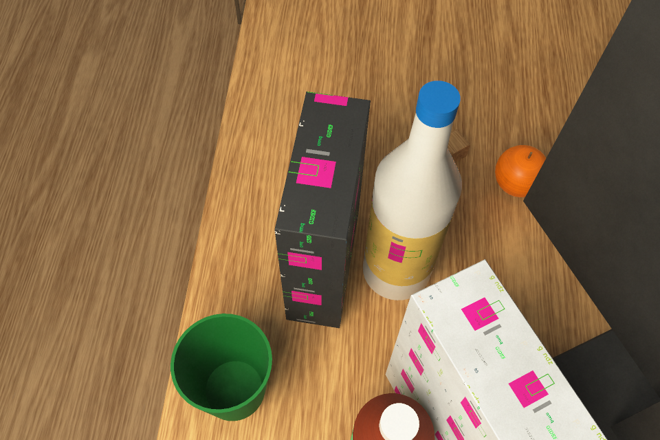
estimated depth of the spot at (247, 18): 919 mm.
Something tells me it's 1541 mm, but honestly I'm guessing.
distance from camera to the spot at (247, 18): 919 mm.
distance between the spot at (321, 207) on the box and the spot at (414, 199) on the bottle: 78 mm.
